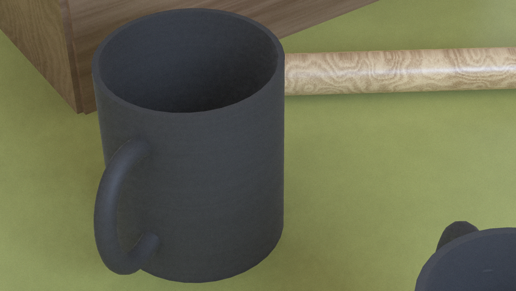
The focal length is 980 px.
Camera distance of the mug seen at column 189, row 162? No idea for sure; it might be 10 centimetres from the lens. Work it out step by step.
Actual size ≈ 8.4 cm
Edges: (102, 145), (283, 145)
Size in pixels = 283 - 102 = 181 px
Distance = focal length × actual size / size in pixels = 980 × 8.4 / 181 = 45.5 cm
